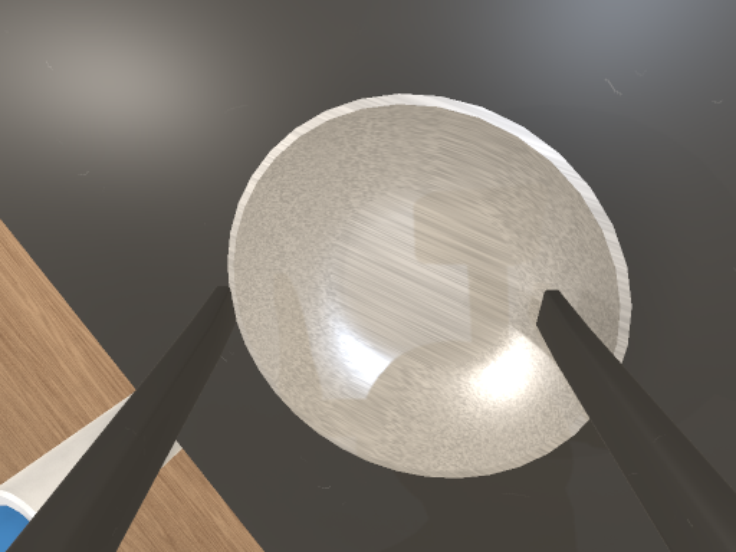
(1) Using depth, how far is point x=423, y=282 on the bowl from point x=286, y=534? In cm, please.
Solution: 21 centimetres.
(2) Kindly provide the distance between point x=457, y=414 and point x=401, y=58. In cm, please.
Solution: 14.7 centimetres.
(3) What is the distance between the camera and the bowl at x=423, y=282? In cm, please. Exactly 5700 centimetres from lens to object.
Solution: That 5700 centimetres doesn't fit this picture. I'd estimate 18.6 centimetres.
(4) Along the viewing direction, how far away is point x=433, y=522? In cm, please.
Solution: 23.7 centimetres.
